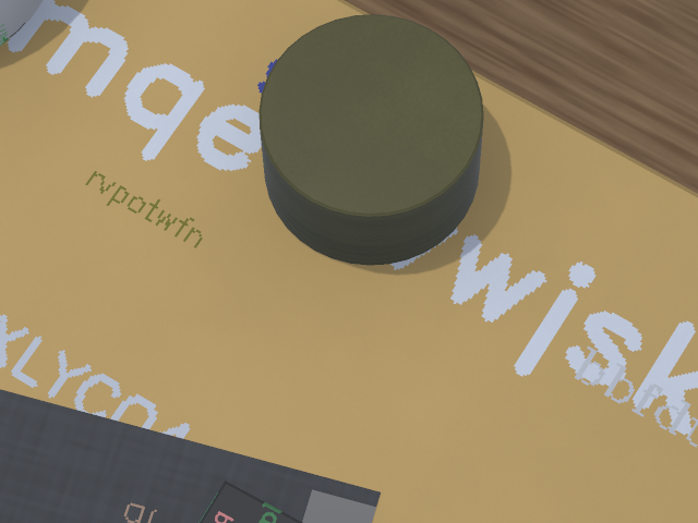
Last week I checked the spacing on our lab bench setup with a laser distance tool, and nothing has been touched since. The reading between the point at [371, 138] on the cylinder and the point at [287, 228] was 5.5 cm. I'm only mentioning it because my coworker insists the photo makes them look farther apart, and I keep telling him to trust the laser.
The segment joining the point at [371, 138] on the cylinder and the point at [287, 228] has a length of 5.5 cm.
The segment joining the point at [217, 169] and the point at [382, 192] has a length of 8 cm.
